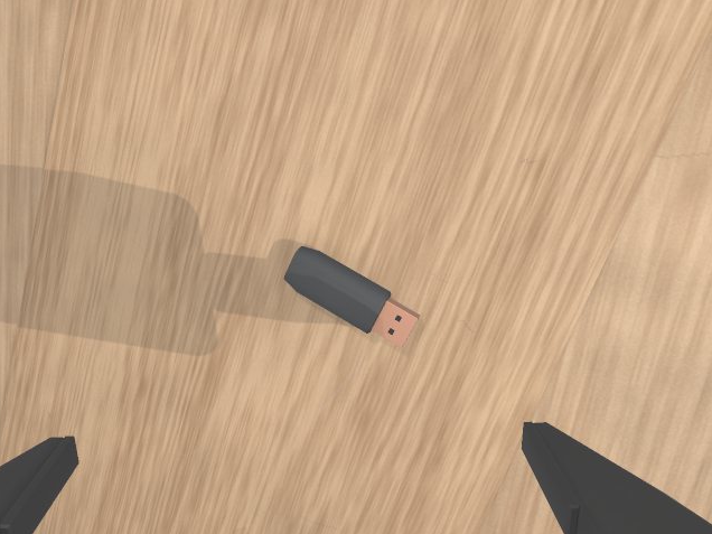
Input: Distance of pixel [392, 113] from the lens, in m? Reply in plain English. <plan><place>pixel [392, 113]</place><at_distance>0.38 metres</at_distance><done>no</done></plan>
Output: Pixel [392, 113] sits 0.19 metres from the camera.
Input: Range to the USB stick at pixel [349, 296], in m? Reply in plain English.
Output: The distance from the camera to the USB stick at pixel [349, 296] is 0.2 metres.
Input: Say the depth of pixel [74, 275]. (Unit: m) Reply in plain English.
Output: Measured from the camera, pixel [74, 275] is 0.24 metres away.
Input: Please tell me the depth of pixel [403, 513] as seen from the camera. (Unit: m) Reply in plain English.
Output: The camera sees pixel [403, 513] at a depth of 0.22 metres.
